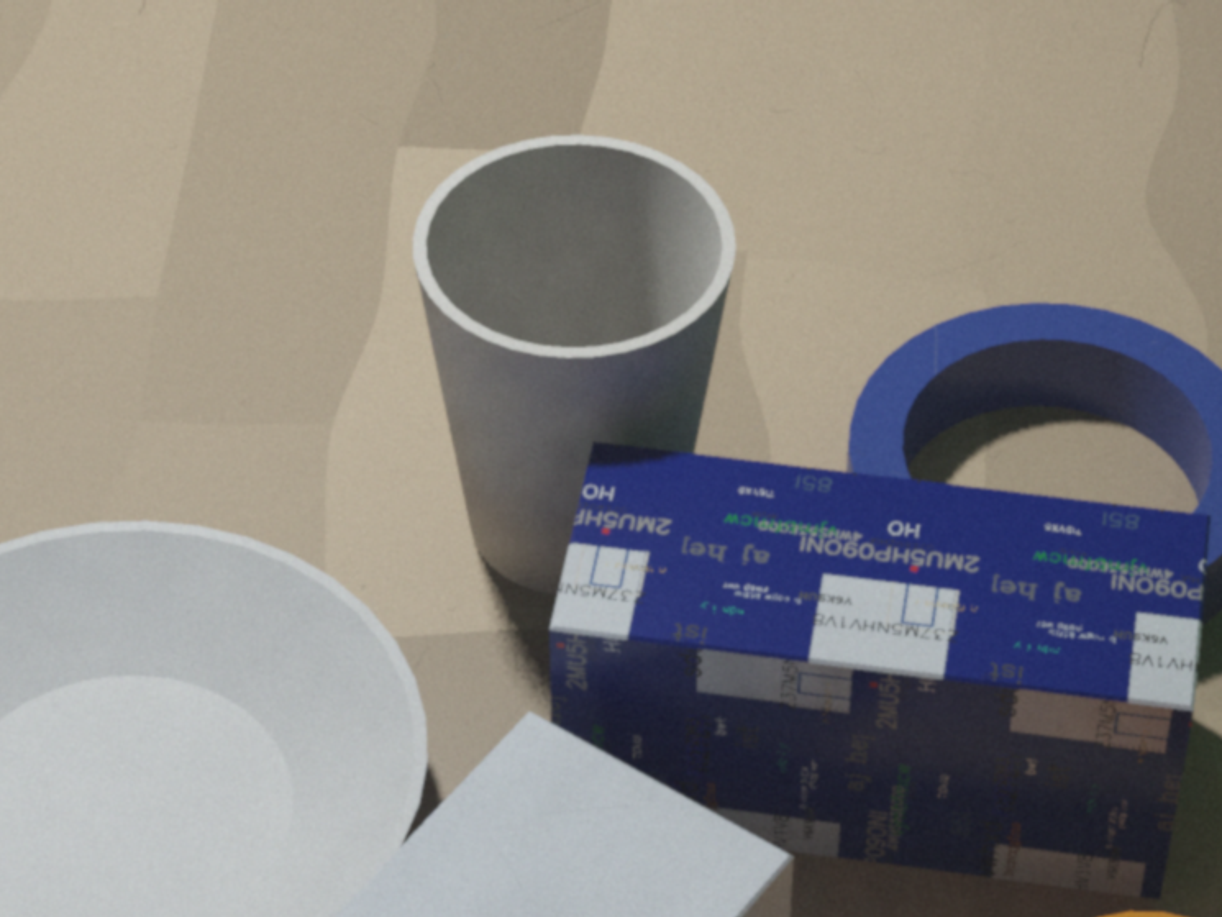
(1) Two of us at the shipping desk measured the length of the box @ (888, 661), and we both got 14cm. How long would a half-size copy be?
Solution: 7cm
